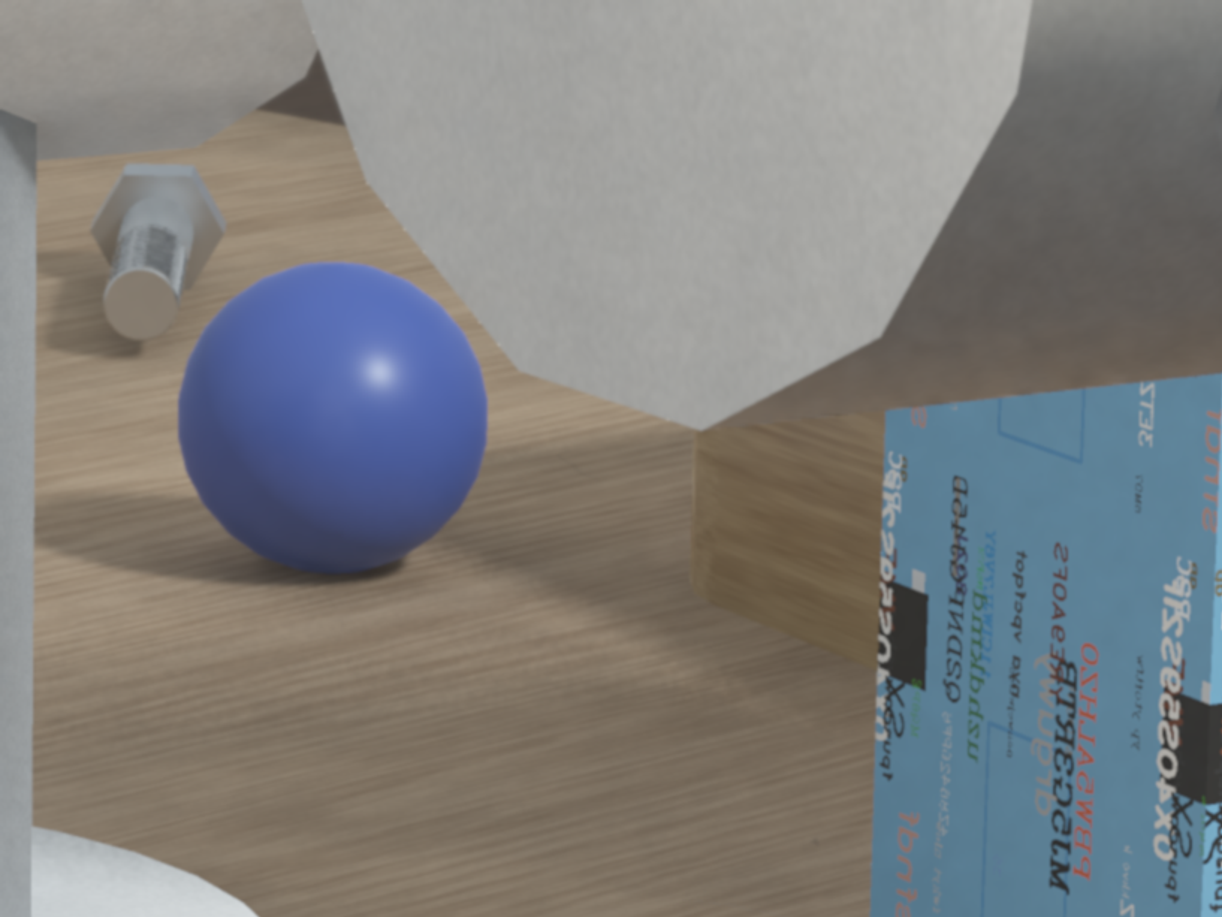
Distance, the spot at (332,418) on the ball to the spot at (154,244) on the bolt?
181 mm

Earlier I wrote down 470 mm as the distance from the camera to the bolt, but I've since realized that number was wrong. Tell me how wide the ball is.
42 mm

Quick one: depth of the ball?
1107 mm

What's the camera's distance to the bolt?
1281 mm

